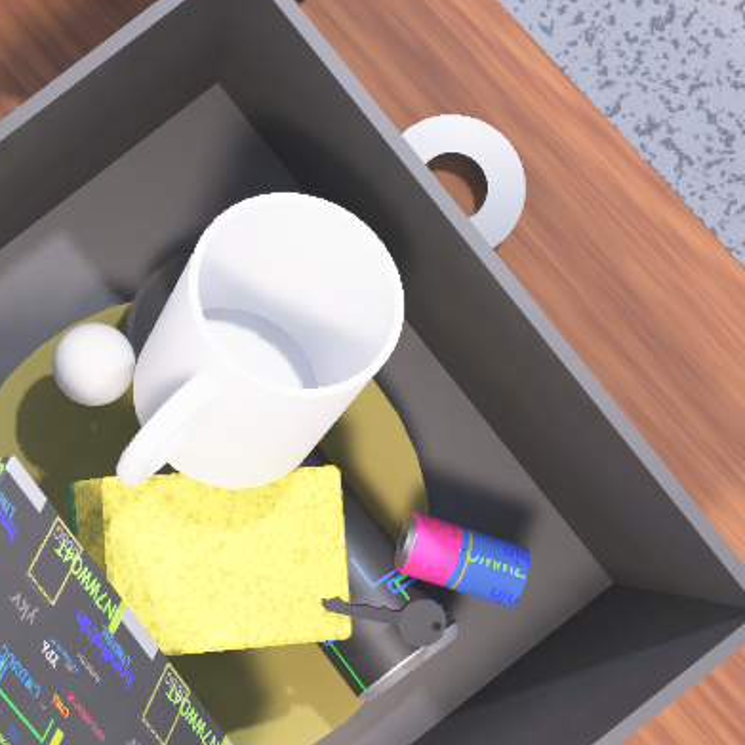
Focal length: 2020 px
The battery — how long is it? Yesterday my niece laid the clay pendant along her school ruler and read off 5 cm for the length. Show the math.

Distance from the camera ~ 83.2 cm
Edges: (398, 539), (525, 580)
Apparent span = sqrt((525 - 398)**2 + (580 - 539)**2) = 133 px
Real span = distance from the camera * apparent span / focal length = 83.2 * 133 / 2020 = 5.5 cm
